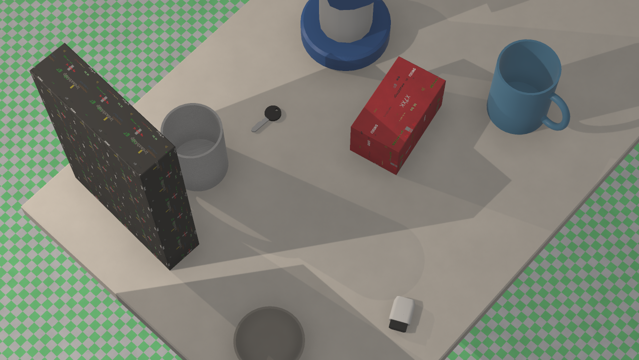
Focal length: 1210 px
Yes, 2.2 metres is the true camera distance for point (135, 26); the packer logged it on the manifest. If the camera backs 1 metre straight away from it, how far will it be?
That comes to 3.2 metres.
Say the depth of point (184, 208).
That's 1.23 metres.
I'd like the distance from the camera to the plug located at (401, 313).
The depth is 1.29 metres.
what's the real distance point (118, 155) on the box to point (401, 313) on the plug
I get 0.36 metres.
